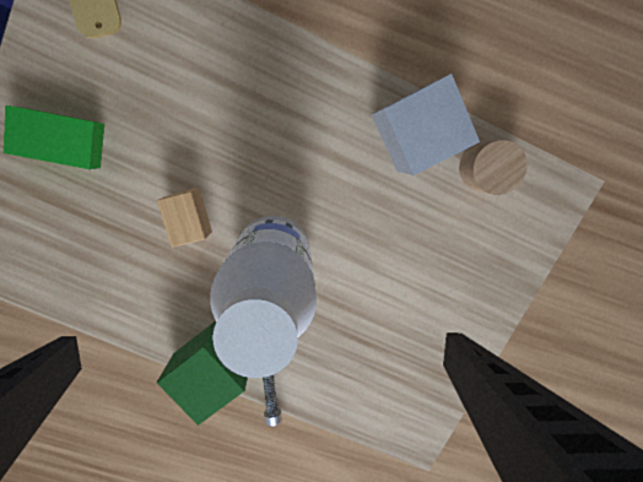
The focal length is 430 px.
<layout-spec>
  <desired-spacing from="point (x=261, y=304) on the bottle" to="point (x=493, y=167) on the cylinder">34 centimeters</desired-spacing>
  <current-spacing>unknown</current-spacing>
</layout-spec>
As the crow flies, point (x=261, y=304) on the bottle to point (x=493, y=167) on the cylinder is 17 centimeters.
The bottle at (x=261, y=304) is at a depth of 15 centimeters.
